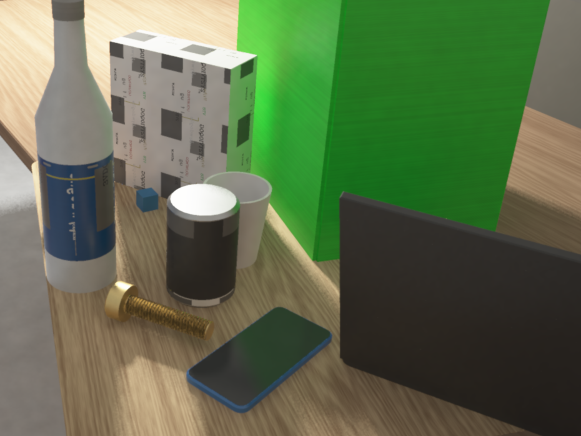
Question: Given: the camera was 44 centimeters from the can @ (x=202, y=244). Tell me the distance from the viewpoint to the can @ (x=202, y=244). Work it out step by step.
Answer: Depth ≈ 44.0 cm (your figure)
So the depth is 44.0 cm.
